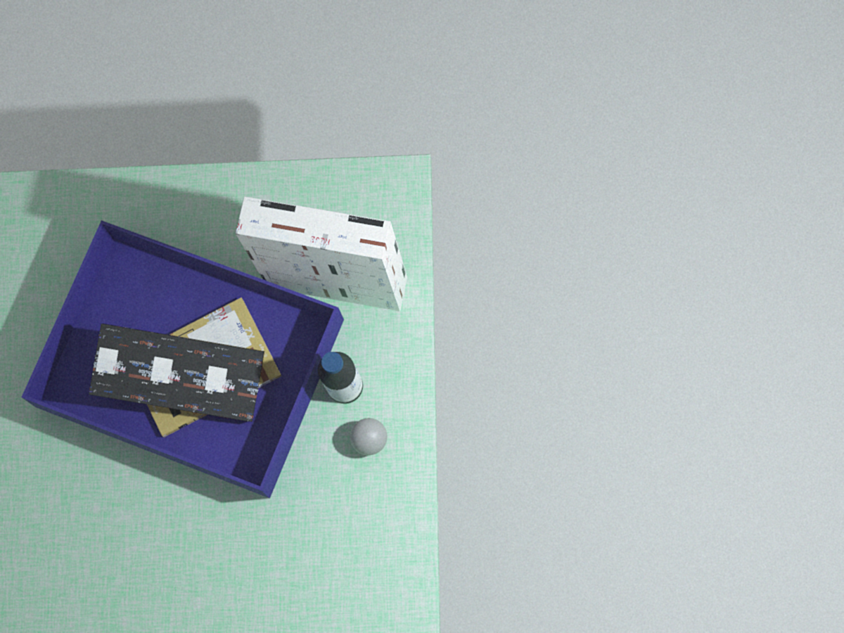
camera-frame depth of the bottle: 2.58 m
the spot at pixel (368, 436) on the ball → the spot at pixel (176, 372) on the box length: 0.31 m
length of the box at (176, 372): 0.25 m
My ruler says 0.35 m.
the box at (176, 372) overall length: 0.35 m
